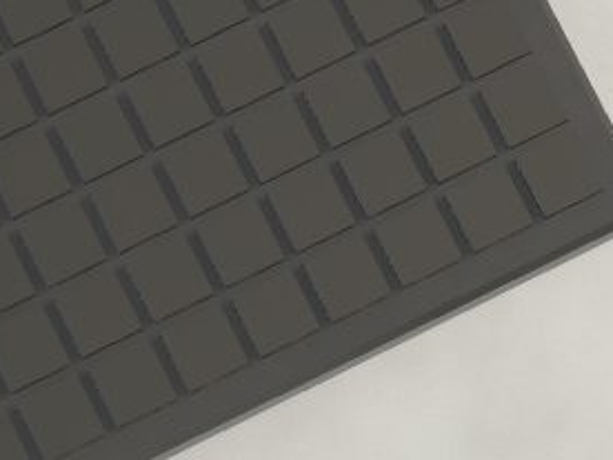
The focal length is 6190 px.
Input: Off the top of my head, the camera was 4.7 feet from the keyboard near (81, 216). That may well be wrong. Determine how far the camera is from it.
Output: 4.9 feet
